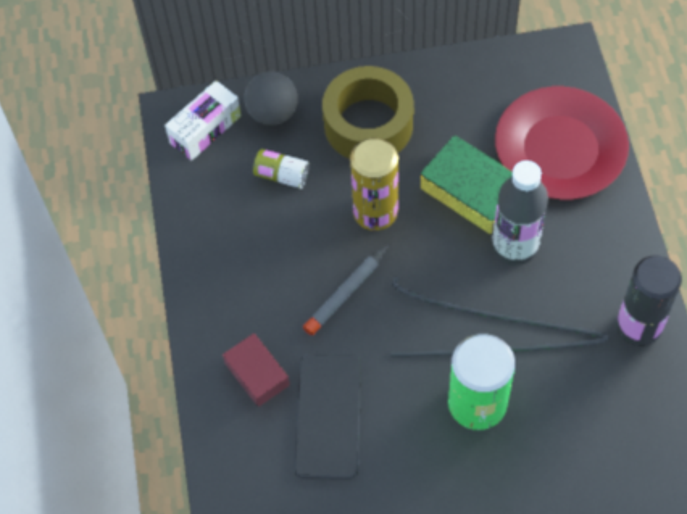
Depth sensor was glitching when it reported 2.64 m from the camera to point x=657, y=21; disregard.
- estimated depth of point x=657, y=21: 2.94 m
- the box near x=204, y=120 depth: 1.69 m
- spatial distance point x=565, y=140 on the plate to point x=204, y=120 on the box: 0.45 m
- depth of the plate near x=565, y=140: 1.7 m
